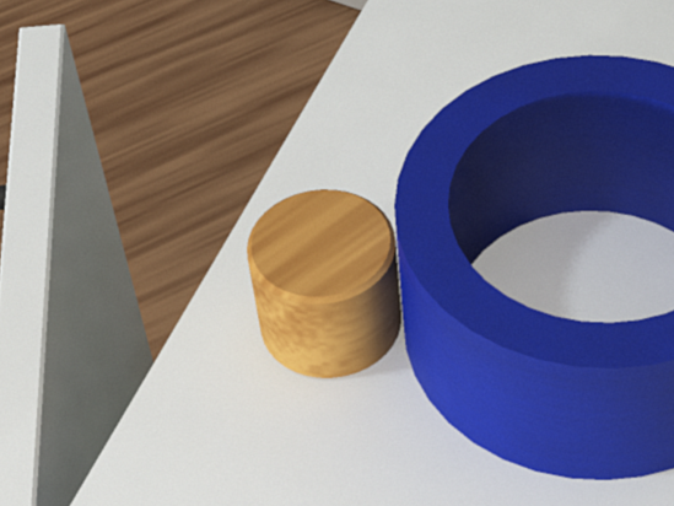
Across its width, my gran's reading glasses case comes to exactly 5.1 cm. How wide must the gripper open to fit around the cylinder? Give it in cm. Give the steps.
Distance from the camera ≈ 46.0 cm
Edges: (254, 292), (396, 274)
Size in the image = √((396 - 254)² + (292 - 274)²) = 143 px
Focal length ≈ 1810 px
Real size = distance from the camera · size in the image / focal length = 46.0 · 143 / 1810 = 3.6 cm
